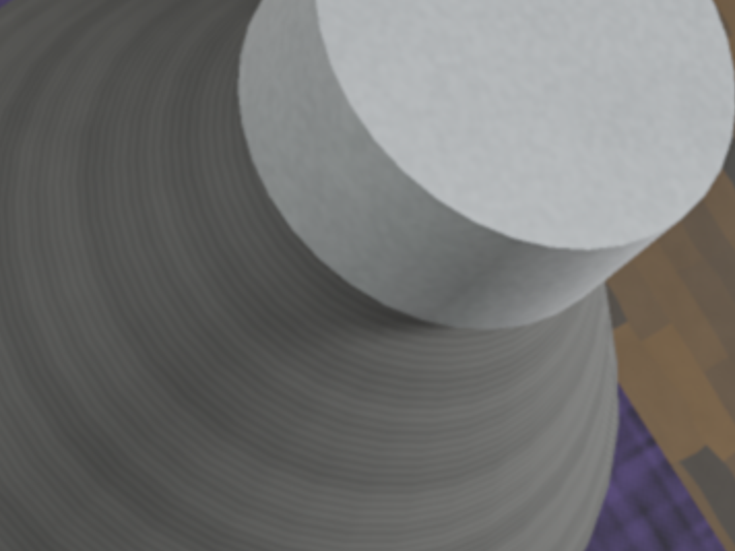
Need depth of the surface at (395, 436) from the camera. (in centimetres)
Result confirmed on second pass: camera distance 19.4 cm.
19.4 cm
